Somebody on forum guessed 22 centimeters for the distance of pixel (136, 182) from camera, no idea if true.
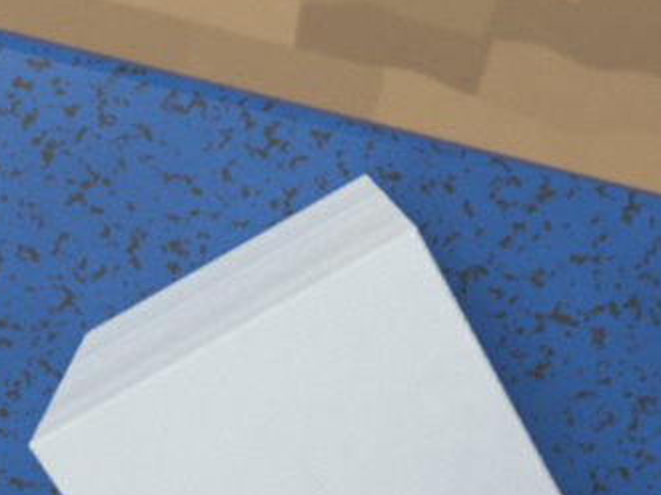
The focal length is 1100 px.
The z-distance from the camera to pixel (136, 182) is 20 centimeters.
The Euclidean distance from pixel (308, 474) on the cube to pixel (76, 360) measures 5 centimeters.
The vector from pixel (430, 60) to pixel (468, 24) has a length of 4 centimeters.
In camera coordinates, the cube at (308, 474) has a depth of 15 centimeters.
